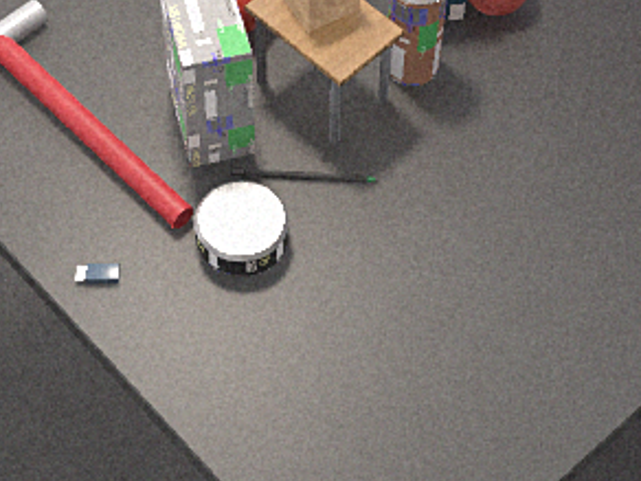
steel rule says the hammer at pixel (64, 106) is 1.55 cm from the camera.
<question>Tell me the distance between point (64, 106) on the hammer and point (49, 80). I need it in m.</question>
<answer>roughly 0.04 m</answer>
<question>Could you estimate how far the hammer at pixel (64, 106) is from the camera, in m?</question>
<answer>Roughly 1.55 m. The 1.55 cm figure must have the wrong number or unit.</answer>
